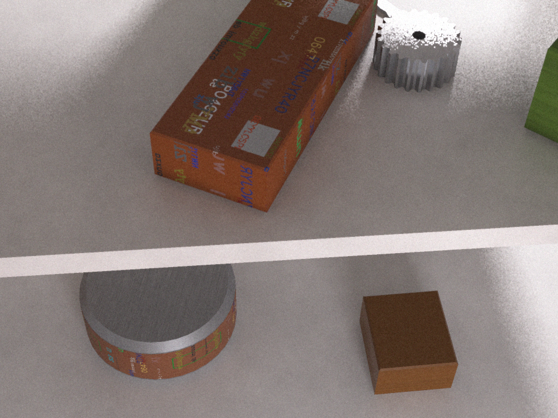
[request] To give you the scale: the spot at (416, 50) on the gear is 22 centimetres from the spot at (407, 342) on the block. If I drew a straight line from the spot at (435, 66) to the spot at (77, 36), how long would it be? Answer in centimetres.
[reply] 21
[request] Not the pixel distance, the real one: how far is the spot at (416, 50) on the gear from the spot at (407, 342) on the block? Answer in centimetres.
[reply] 22
